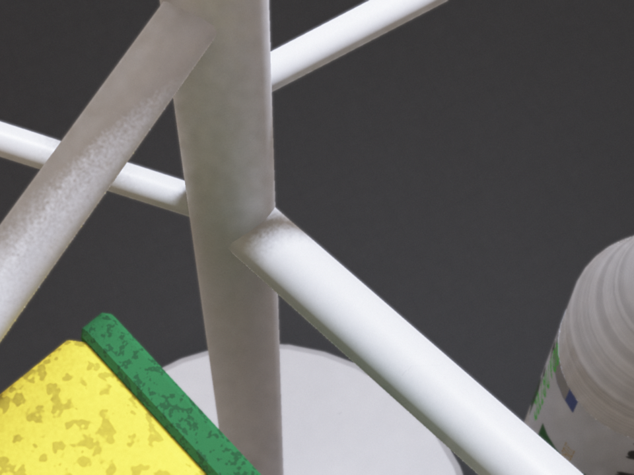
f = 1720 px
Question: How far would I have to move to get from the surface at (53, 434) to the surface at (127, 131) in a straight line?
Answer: 4.8 cm

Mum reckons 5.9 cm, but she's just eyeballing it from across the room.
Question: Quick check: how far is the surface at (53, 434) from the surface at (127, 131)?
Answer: 4.8 cm

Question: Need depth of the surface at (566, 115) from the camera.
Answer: 70 cm

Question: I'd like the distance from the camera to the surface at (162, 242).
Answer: 67.5 cm

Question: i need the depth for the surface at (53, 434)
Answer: 26.5 cm

